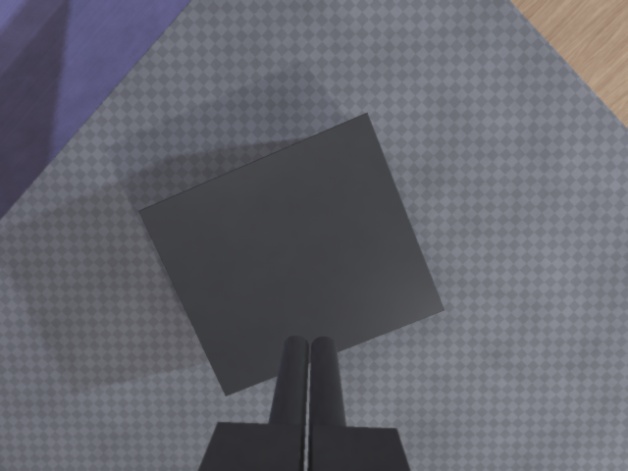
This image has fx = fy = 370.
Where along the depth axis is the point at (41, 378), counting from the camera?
15.2in
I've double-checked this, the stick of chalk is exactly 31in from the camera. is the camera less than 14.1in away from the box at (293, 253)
yes
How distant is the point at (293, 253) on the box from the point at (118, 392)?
10.3in
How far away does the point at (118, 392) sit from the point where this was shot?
15.2in
